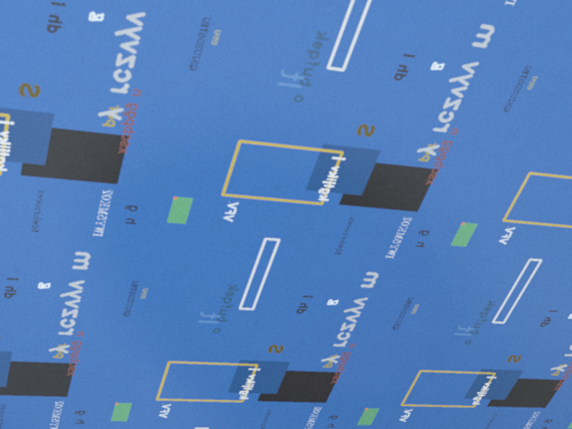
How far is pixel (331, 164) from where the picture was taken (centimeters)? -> 20.8 centimeters
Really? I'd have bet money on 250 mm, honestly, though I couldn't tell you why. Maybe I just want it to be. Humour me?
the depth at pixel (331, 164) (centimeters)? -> 20.8 centimeters
